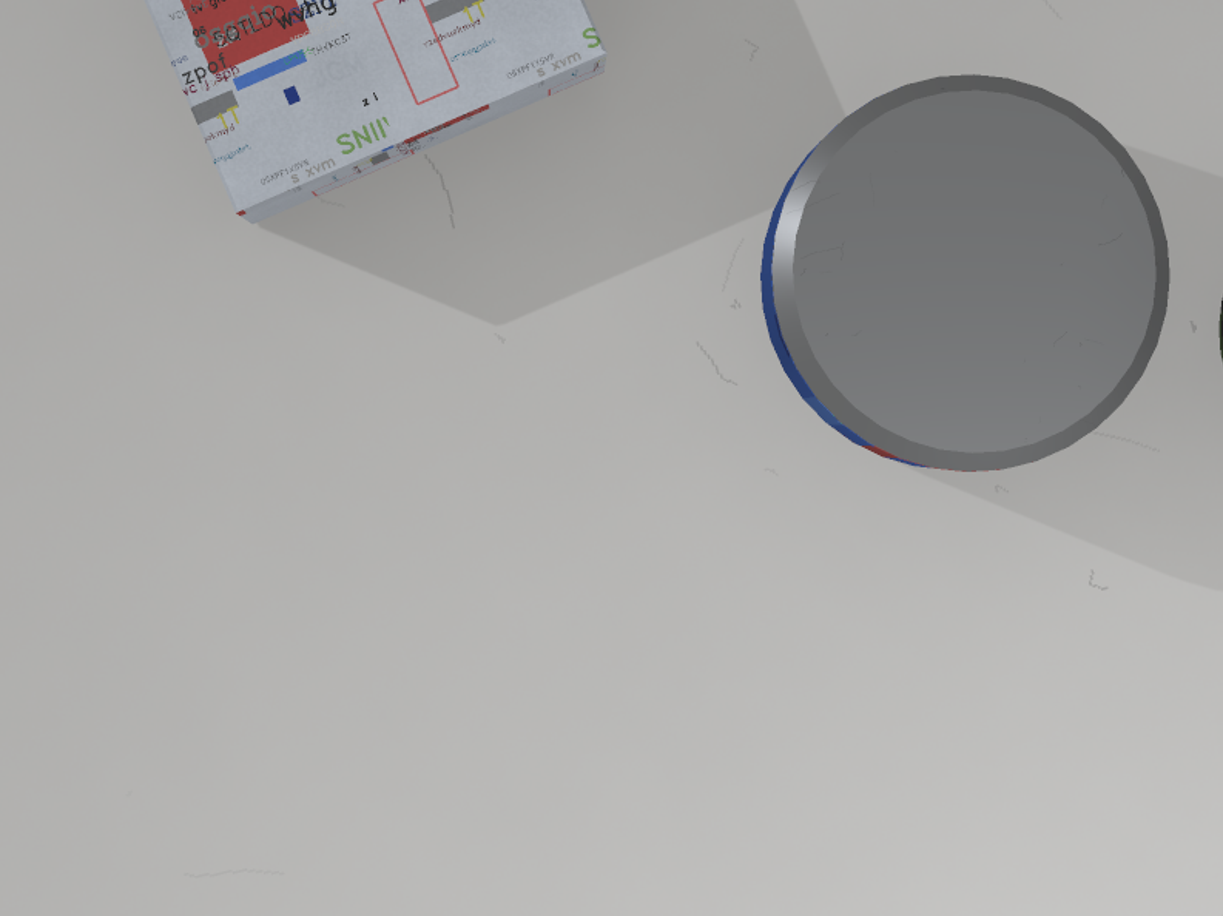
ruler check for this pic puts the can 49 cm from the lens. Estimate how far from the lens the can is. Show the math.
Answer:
Depth = 49.0 cm, as given
There's nothing to calculate: the depth is 49.0 cm.
